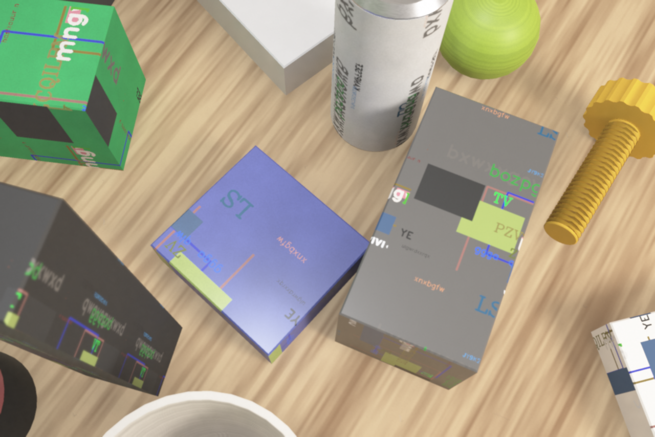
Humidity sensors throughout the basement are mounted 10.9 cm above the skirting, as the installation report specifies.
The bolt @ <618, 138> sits 37.4 cm from the camera.
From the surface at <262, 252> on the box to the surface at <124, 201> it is 9.6 cm.
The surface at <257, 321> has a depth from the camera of 34 cm.
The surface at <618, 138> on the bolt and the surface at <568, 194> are 4.3 cm apart.
